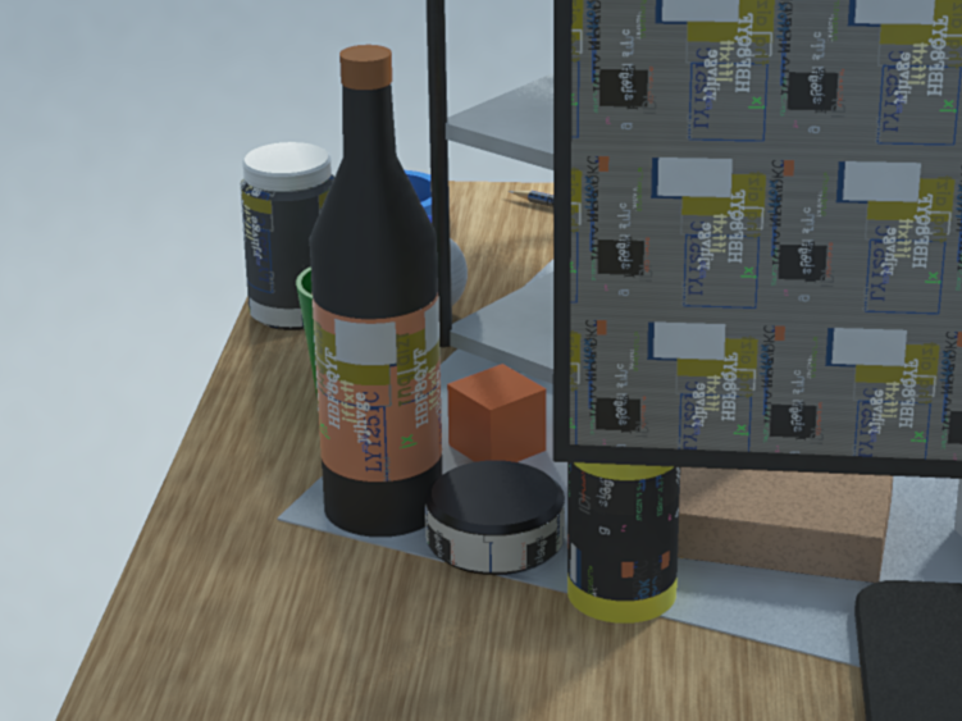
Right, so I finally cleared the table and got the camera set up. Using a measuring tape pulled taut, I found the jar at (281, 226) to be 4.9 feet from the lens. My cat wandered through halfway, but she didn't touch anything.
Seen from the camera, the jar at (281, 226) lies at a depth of 4.9 feet.
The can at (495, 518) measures 0.3 feet across.
